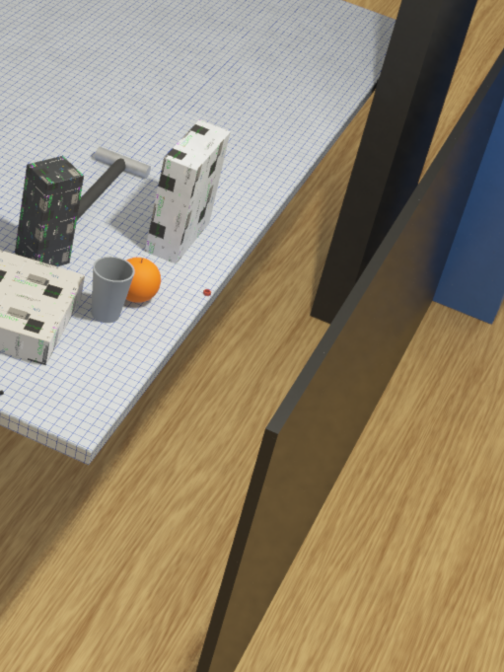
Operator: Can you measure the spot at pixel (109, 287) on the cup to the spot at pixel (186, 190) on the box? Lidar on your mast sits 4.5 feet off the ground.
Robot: About 0.8 feet
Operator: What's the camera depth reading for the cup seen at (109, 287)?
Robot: About 8.1 feet
